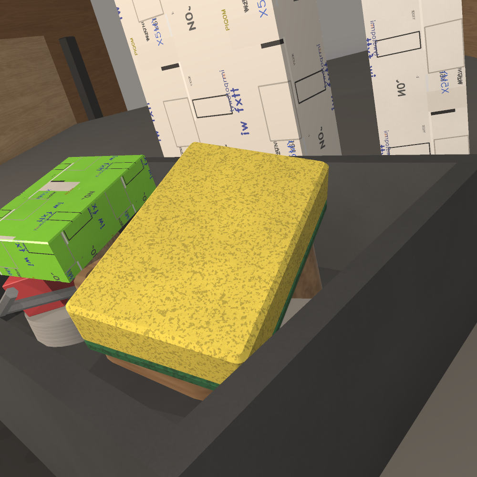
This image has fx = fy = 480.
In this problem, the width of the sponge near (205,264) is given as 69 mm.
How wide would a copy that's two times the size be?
138 mm
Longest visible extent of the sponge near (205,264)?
Roughly 103 mm
